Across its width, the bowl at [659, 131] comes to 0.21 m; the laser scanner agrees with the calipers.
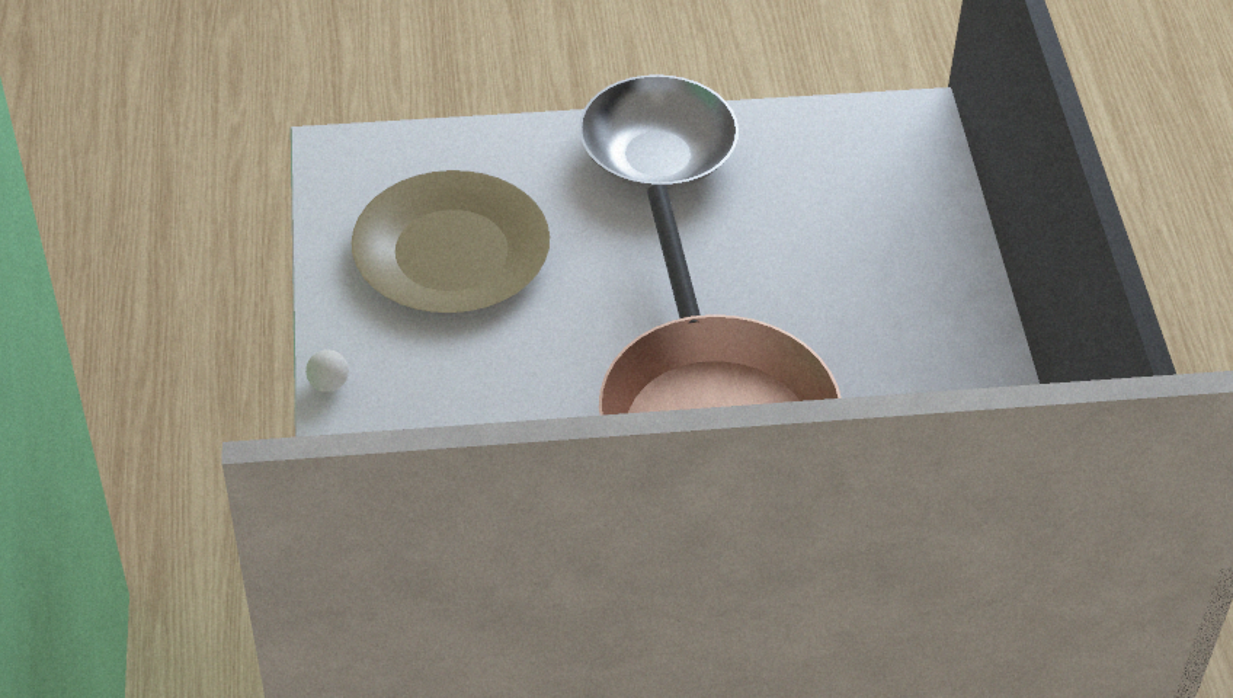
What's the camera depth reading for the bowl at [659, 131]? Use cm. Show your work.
Real size ≈ 21.0 cm (from the question)
Endpoints: (580, 131), (737, 131)
Size in pixels = 737 - 580 = 157 px
Focal length ≈ 2280 px
Distance = focal length × real size / size in pixels = 2280 × 21.0 / 157 = 305.0 cm
